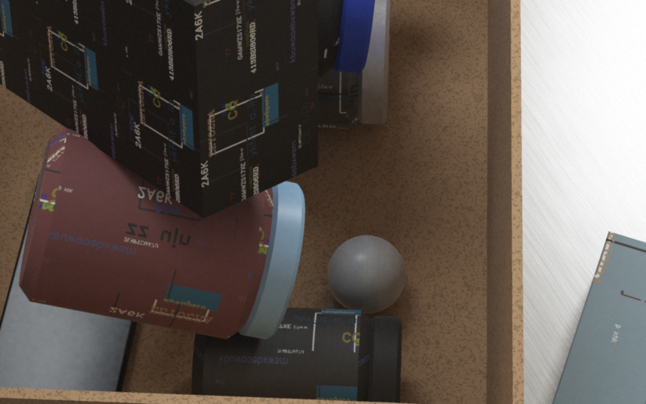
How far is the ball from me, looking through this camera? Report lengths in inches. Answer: 33.5 inches
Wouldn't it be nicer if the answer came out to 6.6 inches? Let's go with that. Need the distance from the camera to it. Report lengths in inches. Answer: 33.5 inches
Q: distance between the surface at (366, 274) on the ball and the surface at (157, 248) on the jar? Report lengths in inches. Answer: 5.7 inches
